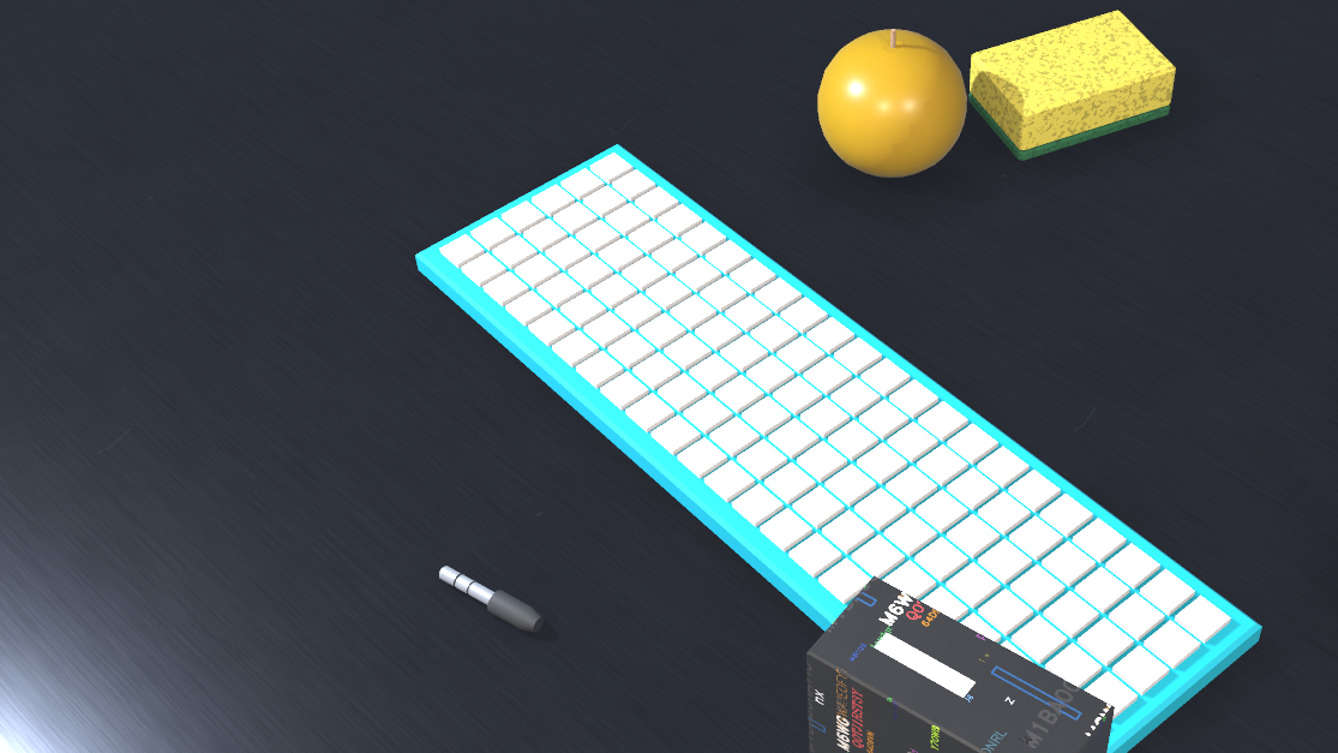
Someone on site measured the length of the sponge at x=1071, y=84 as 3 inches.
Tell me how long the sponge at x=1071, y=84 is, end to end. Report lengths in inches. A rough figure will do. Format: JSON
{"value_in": 3}

